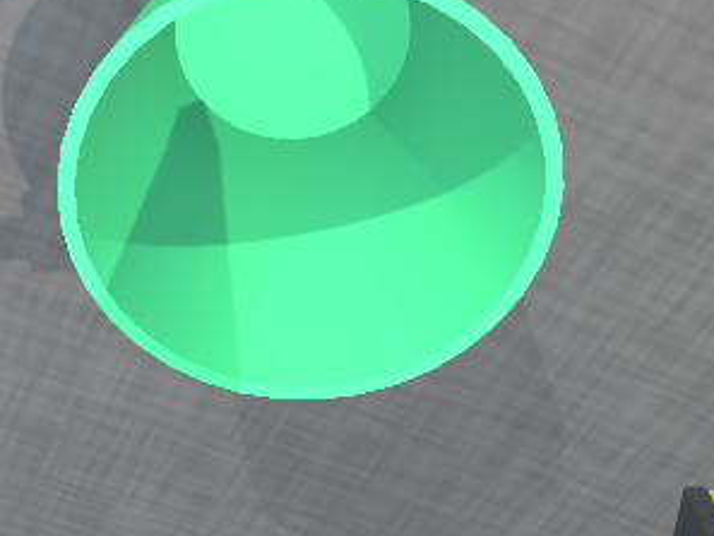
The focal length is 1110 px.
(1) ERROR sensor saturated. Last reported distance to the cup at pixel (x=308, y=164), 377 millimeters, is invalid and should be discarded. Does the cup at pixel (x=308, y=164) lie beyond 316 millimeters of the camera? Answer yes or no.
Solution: no
